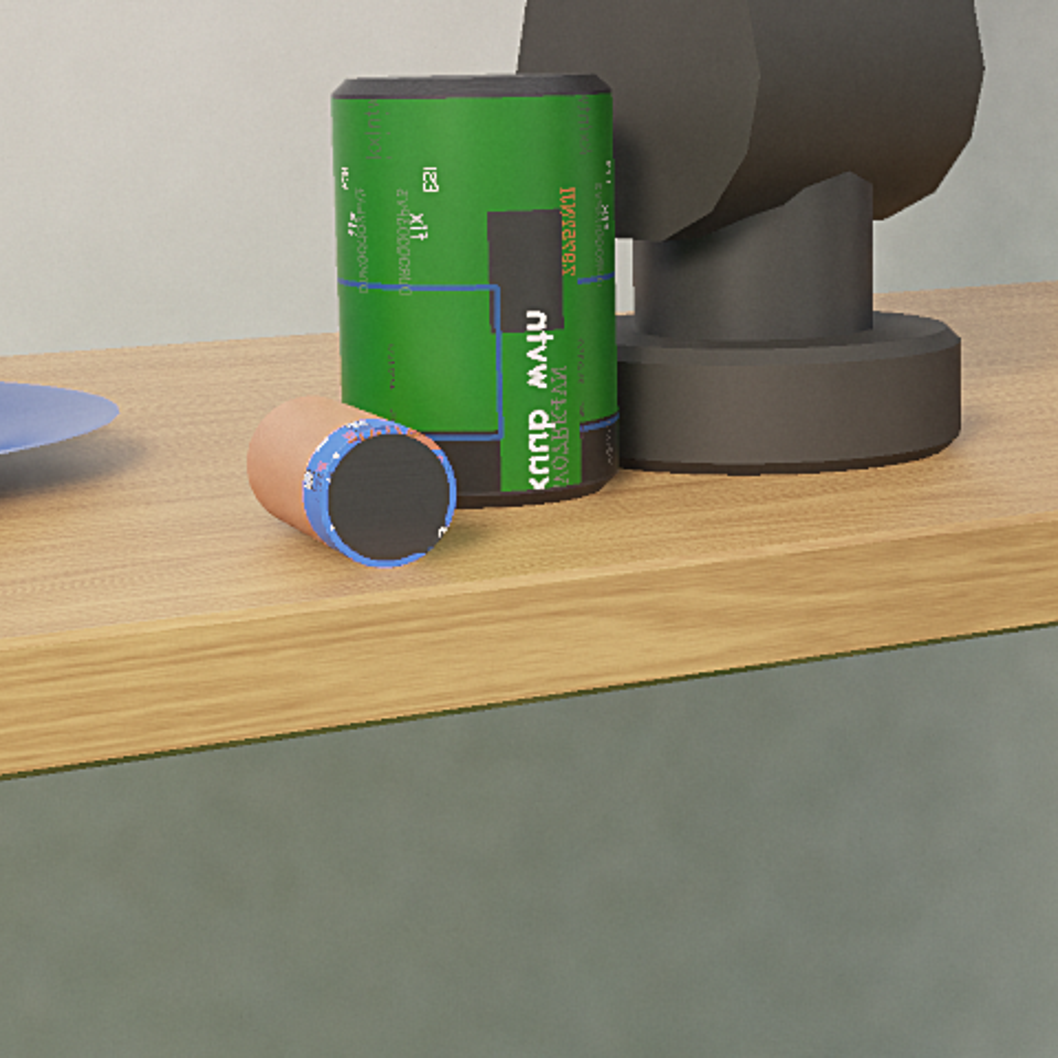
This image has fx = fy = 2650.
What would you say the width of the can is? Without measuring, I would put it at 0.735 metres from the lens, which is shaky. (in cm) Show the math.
Distance ~ 69.0 cm
Opposite edges: (337, 294), (612, 288)
Apparent span = sqrt((612 - 337)**2 + (294 - 288)**2) = 275 px
Actual span = distance * apparent span / focal length = 69.0 * 275 / 2650 = 7.2 cm
